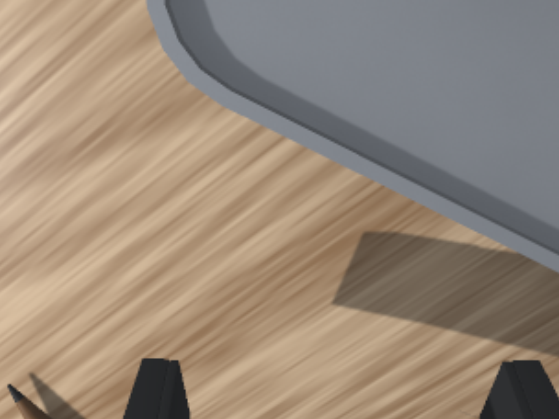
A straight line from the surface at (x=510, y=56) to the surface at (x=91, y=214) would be 111 millimetres long.
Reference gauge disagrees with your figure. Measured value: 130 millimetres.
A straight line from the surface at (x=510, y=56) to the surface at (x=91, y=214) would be 130 millimetres long.
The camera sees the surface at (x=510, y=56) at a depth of 152 millimetres.
